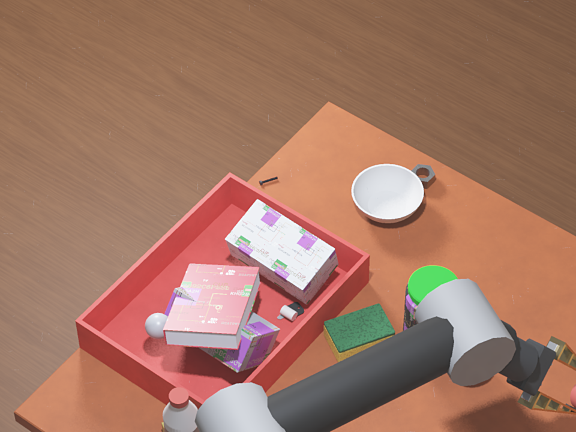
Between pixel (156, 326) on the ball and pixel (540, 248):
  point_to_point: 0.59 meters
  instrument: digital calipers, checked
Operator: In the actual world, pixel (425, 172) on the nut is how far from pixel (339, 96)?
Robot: About 0.86 meters.
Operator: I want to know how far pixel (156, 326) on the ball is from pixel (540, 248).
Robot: 0.59 meters.
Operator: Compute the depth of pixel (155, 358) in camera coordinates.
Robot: About 2.63 meters.
